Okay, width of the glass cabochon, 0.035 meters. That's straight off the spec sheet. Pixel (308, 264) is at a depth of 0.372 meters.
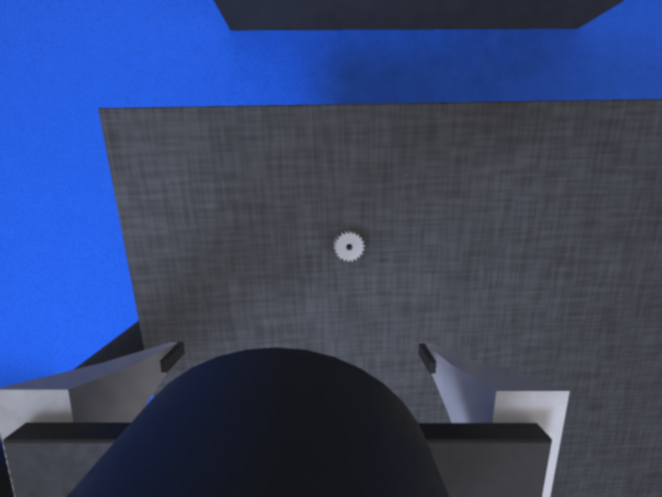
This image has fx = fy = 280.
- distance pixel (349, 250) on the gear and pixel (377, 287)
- 0.071 meters
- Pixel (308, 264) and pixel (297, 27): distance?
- 0.895 meters
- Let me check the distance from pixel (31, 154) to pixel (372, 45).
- 1.205 meters
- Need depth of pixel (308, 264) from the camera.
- 0.372 meters
